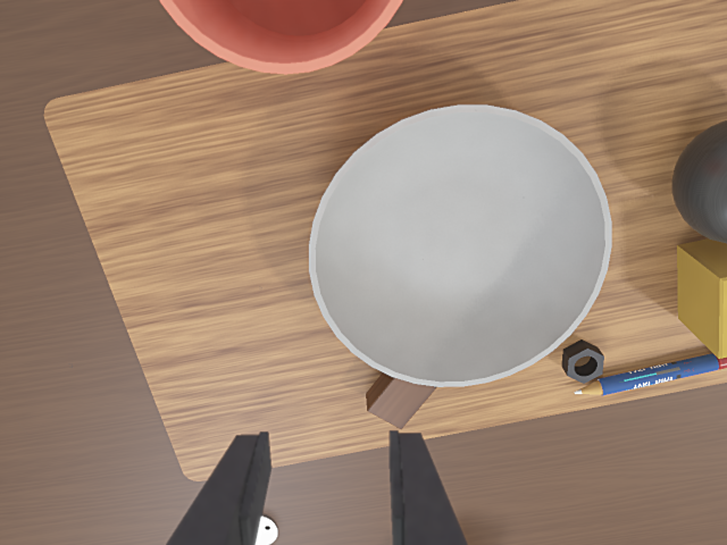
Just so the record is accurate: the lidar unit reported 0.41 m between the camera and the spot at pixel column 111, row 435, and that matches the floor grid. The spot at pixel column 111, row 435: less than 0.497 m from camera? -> yes
